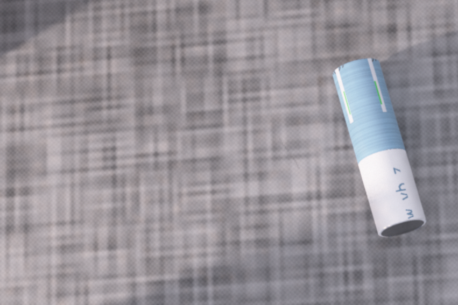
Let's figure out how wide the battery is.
1.8 cm
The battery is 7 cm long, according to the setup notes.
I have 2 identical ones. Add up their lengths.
14 cm
